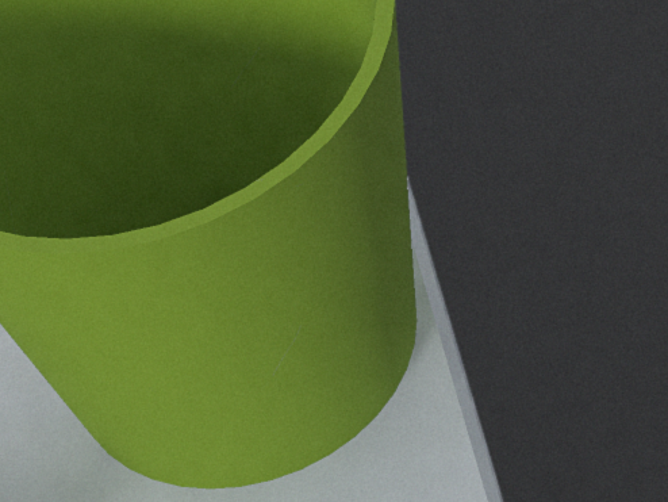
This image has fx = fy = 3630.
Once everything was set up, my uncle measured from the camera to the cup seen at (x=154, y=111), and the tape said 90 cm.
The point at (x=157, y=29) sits 88.6 cm from the camera.
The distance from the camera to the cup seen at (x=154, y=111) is 90 cm.
